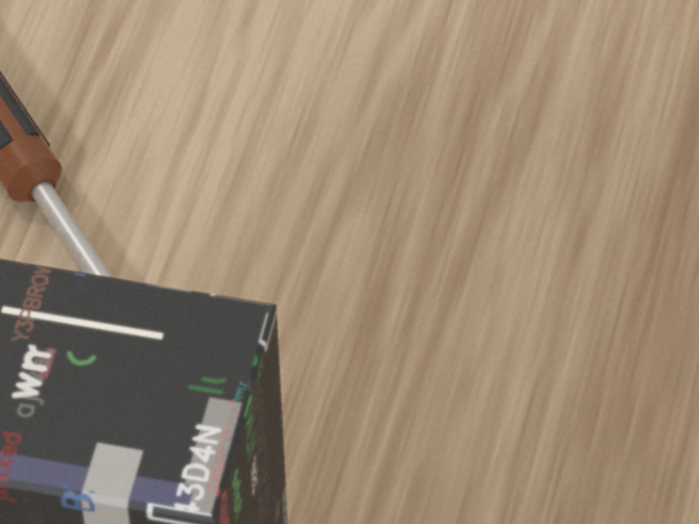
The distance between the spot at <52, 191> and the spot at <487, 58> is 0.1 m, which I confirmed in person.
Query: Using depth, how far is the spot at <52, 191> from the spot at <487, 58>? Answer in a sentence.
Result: As the crow flies, the spot at <52, 191> to the spot at <487, 58> is 0.1 m.
